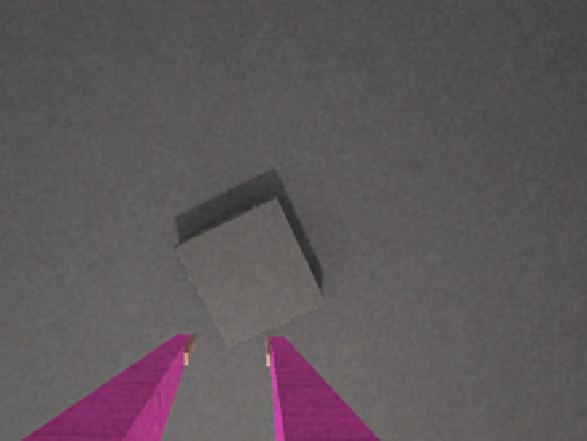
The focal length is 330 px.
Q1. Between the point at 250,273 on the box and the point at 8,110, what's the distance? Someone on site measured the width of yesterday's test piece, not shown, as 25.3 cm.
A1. about 29 cm

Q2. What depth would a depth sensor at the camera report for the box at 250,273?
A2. about 32.4 cm

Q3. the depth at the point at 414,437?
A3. about 40.1 cm

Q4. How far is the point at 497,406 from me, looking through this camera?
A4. about 40.8 cm

